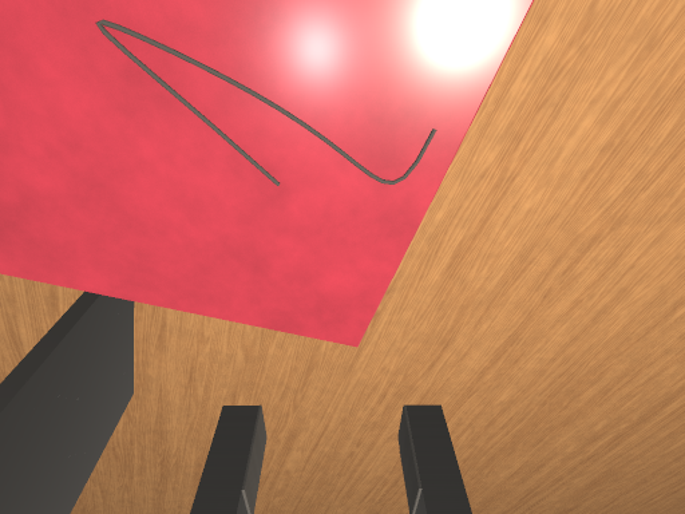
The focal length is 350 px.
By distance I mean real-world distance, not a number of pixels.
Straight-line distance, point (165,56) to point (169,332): 148 cm.
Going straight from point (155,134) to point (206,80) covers 6.8 cm.
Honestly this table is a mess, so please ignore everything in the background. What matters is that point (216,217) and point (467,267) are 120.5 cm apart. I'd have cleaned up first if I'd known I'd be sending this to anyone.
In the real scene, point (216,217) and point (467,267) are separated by 120.5 cm, point to point.
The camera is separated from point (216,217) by 35.4 cm.
